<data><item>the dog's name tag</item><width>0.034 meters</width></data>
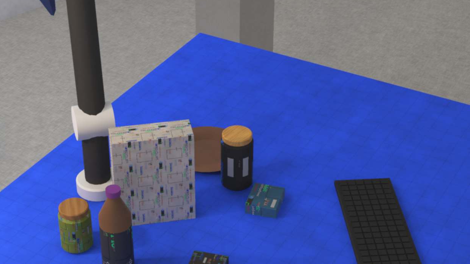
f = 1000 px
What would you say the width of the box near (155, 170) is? The true width of the box near (155, 170) is 0.18 meters.
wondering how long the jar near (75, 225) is The true length of the jar near (75, 225), not its pixel size, is 0.12 meters.
